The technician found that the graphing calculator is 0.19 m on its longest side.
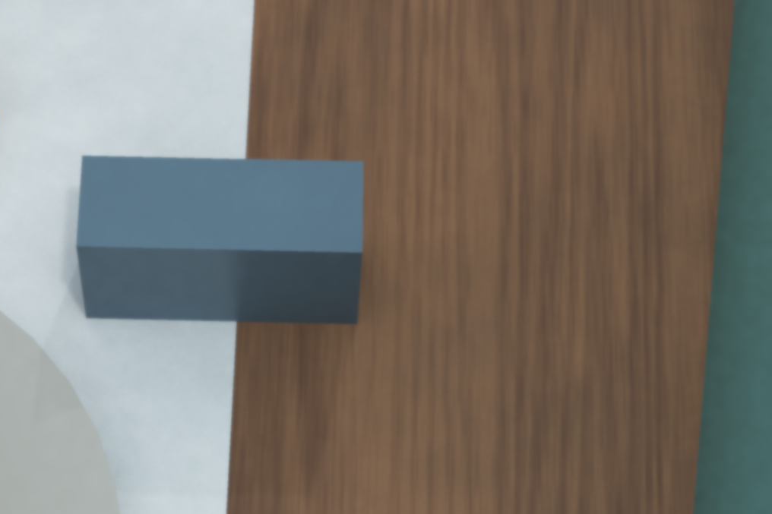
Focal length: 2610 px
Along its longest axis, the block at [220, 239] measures 0.09 m.
